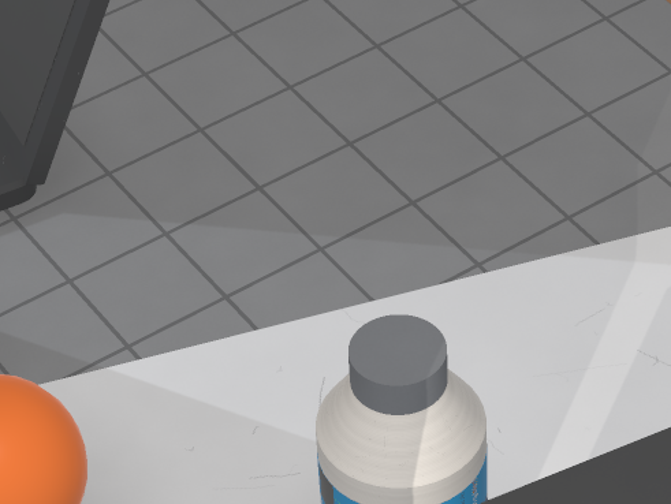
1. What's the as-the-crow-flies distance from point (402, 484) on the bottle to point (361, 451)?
About 16 mm.
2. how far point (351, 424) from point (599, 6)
roughly 332 mm
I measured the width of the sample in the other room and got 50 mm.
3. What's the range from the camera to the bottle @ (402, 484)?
About 837 mm.
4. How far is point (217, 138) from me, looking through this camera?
Depth: 1070 mm.
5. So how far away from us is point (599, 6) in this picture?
Close to 1117 mm.
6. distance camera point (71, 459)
897 mm, roughly.
